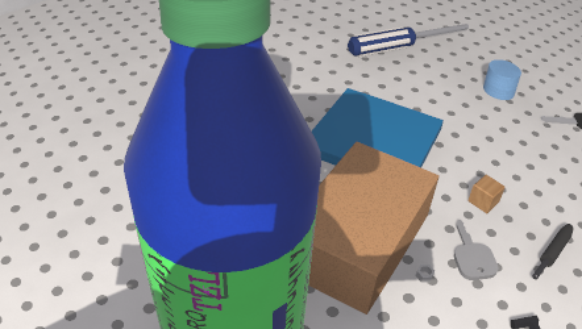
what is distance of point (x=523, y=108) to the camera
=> 18 inches
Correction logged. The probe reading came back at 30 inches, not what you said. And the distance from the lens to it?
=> 30 inches
